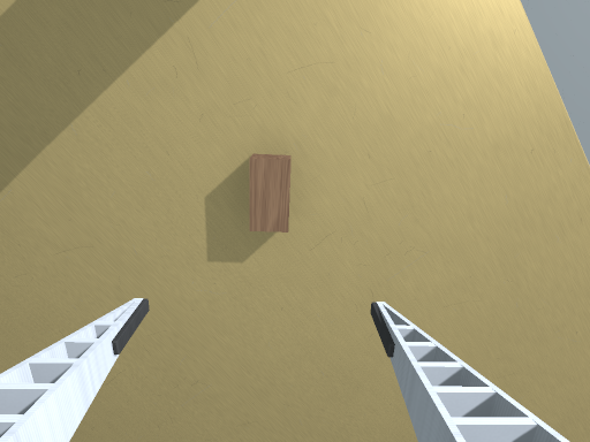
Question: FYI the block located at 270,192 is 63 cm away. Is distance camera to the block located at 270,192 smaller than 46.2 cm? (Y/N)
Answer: N.

